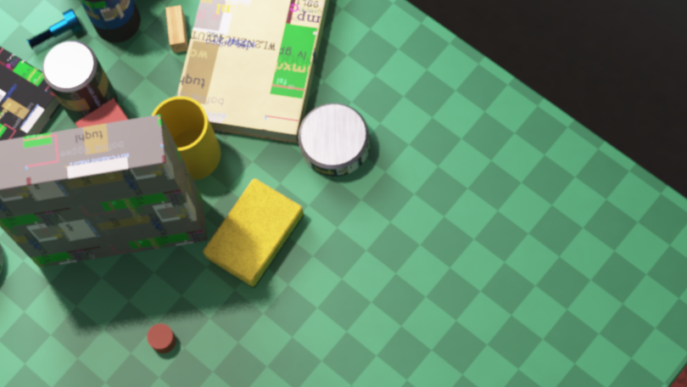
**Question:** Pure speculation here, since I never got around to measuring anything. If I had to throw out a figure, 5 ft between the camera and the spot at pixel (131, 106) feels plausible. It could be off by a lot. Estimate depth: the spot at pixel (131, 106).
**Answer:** 6 ft.

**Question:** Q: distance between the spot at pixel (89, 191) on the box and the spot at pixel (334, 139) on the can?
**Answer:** 1.1 ft.

